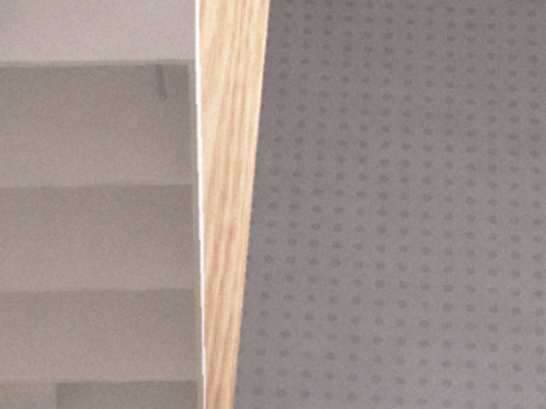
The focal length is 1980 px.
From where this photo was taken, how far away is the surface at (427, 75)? 3.1 metres.
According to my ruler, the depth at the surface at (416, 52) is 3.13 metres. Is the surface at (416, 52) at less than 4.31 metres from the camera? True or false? true
